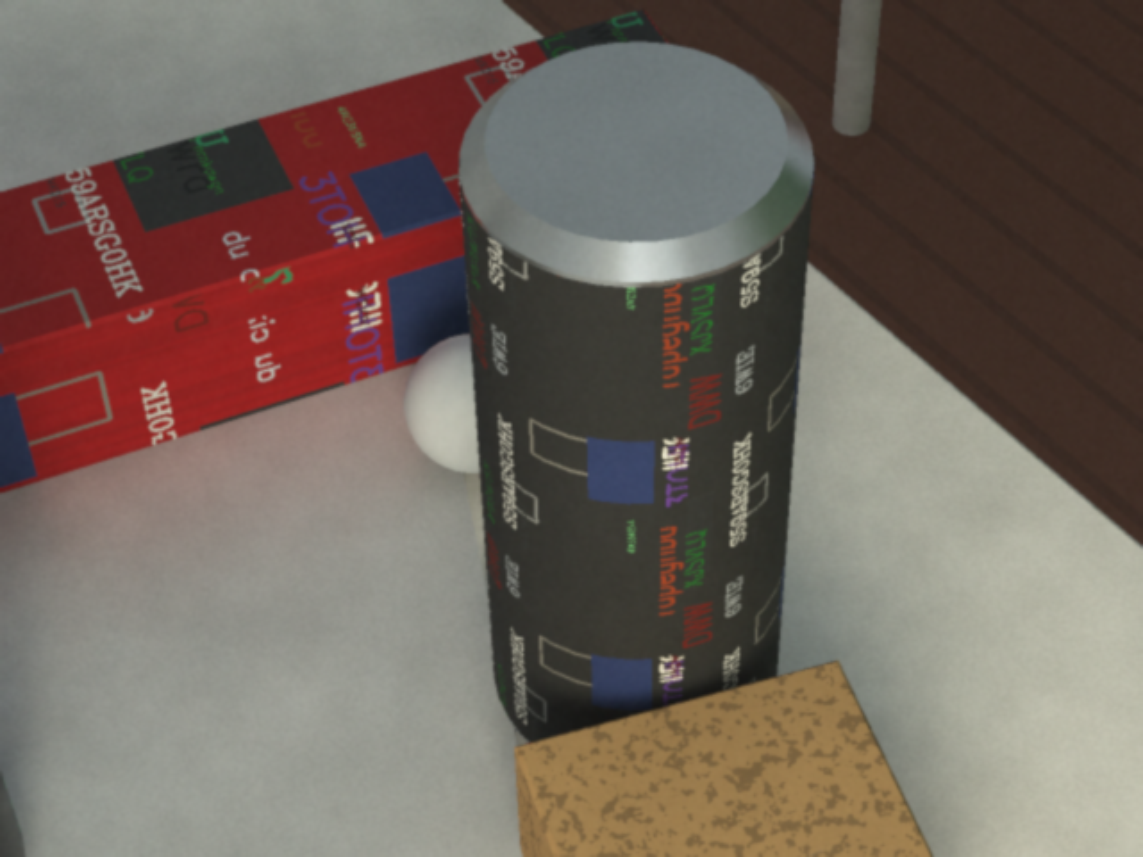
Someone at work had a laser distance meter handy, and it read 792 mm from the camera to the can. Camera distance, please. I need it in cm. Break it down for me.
Distance from the camera ≈ 79.2 cm, as given
Answer: 79.2 cm
